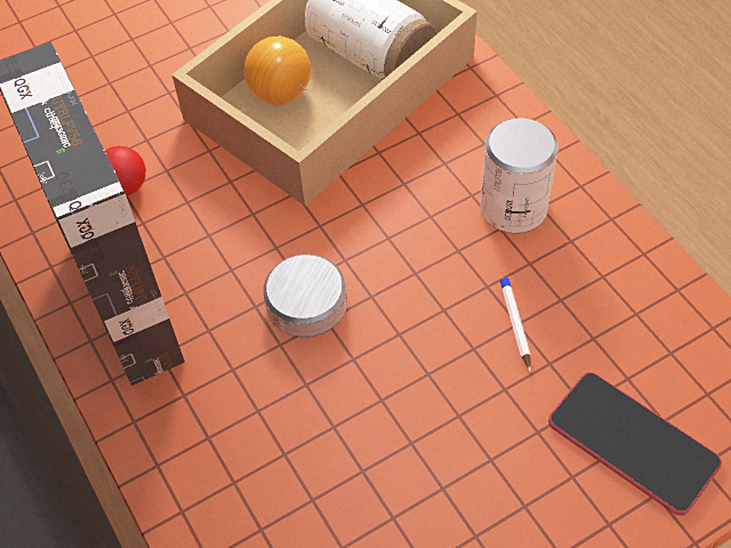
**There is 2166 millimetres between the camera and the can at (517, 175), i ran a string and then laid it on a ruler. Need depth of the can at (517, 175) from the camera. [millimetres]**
It's 2166 millimetres away.

